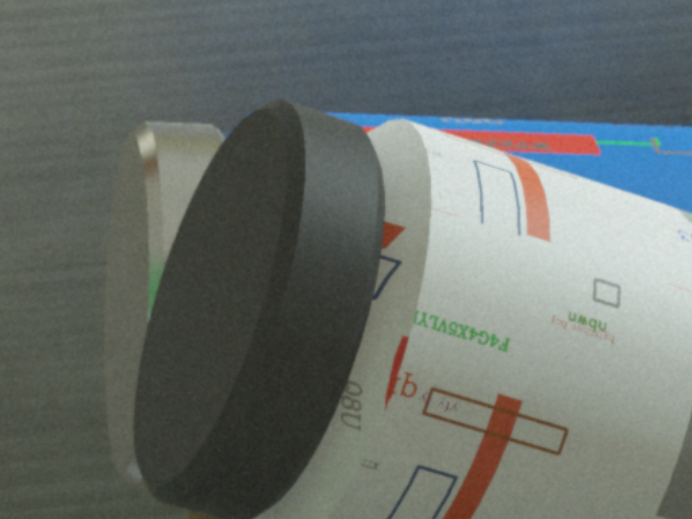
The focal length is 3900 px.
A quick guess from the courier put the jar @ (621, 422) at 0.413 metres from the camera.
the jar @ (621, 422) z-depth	0.542 metres
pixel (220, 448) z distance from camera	0.536 metres
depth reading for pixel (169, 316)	0.574 metres
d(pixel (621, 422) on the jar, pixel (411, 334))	0.033 metres
